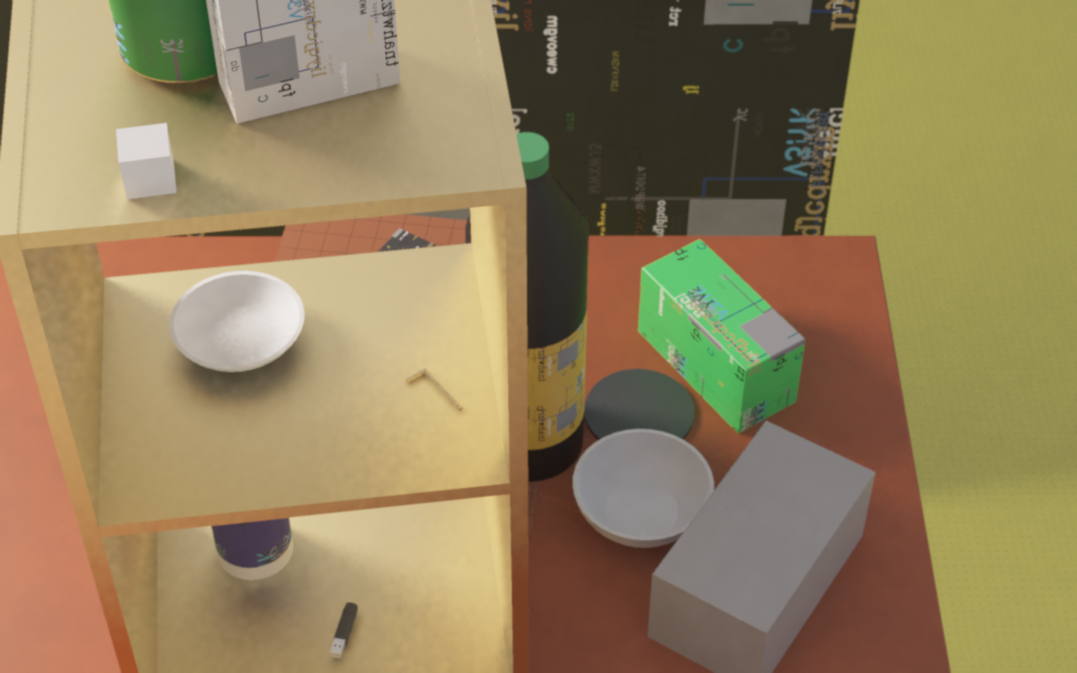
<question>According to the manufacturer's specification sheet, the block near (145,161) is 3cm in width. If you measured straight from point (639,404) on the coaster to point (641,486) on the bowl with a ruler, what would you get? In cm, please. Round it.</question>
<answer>About 10cm</answer>
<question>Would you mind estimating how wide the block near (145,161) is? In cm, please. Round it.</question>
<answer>3cm</answer>
